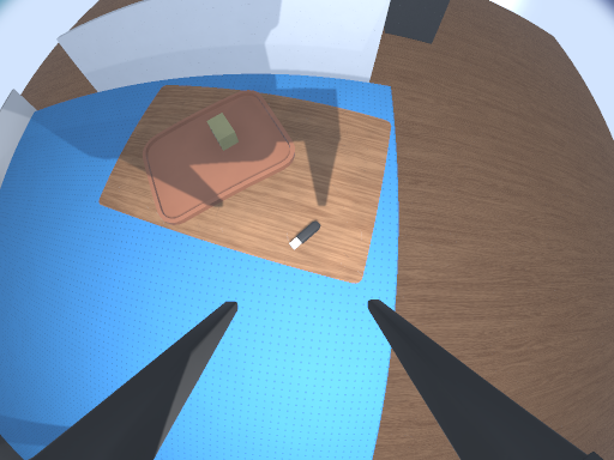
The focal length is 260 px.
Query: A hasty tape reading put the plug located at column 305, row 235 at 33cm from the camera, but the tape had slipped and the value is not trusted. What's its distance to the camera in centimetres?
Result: 39.1cm
